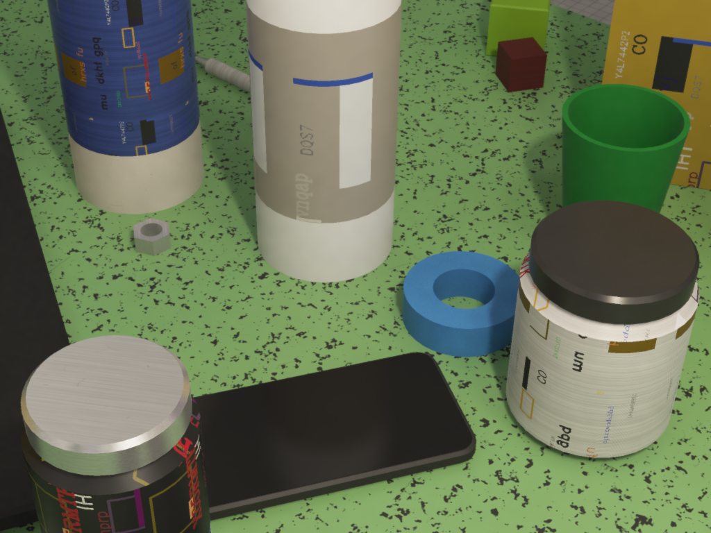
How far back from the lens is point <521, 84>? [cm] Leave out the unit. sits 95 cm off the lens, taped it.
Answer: 95
